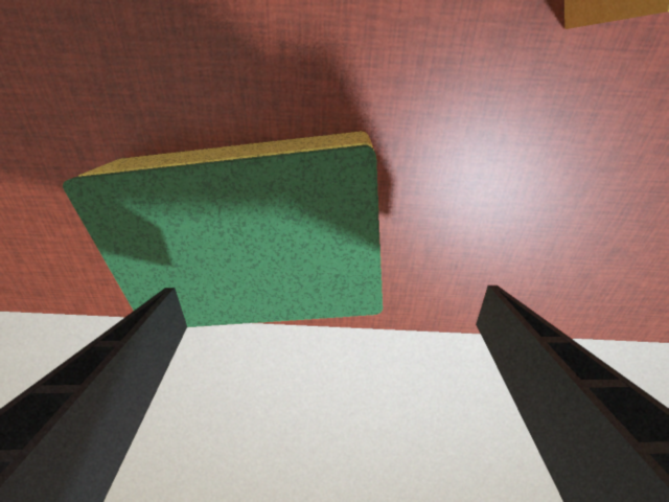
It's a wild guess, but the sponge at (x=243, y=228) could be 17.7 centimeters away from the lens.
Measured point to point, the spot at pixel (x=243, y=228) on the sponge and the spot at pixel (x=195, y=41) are 7.1 centimeters apart.
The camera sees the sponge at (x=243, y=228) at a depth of 11.7 centimeters.
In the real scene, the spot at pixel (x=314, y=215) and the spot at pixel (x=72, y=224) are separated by 13 centimeters, point to point.
